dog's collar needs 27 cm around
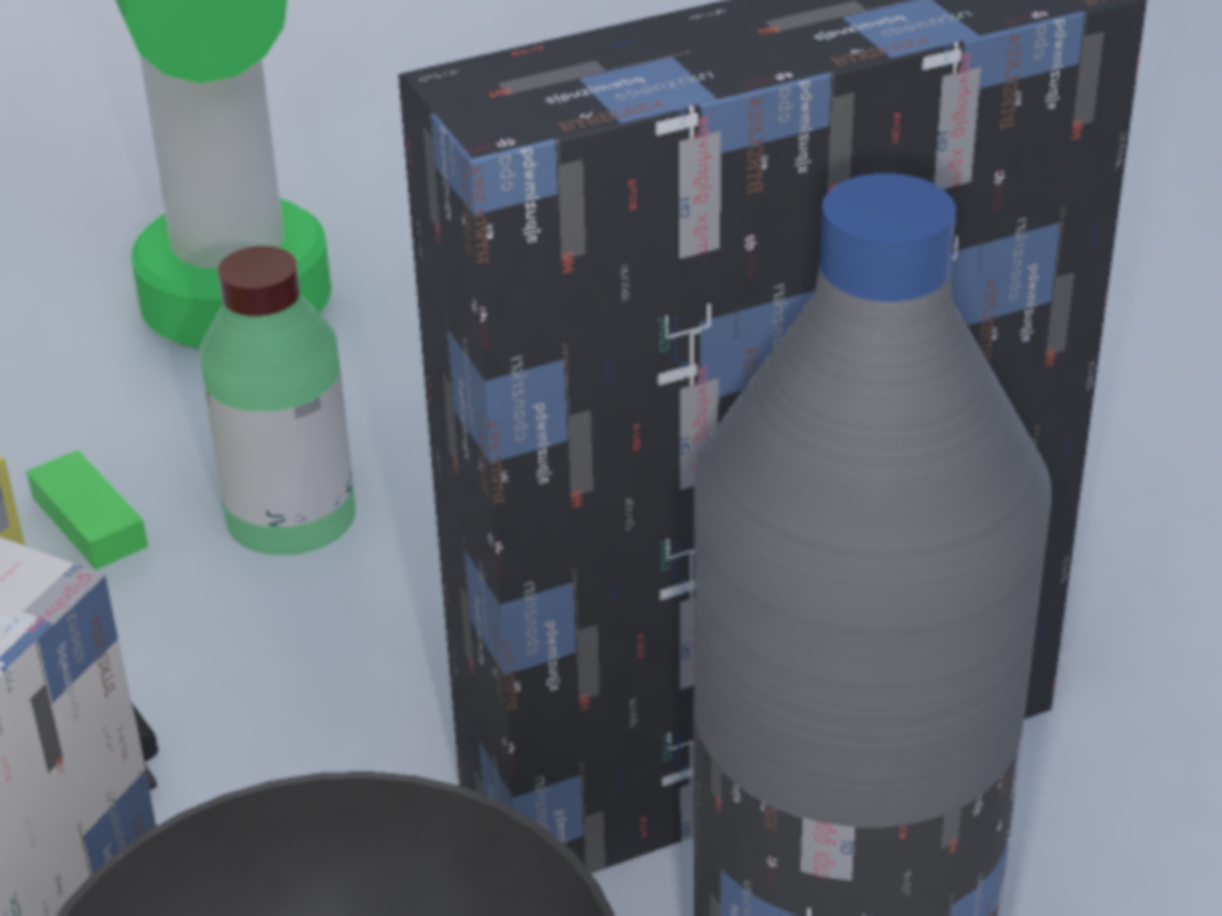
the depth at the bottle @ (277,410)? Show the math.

Physical size ~ 5.2 cm
Opposite edges: (207, 408), (342, 392)
Size in the image = sqrt((342 - 207)**2 + (408 - 392)**2) = 136 px
Focal length ~ 2240 px
Distance = focal length * physical size / size in the image = 2240 * 5.2 / 136 = 85.6 cm
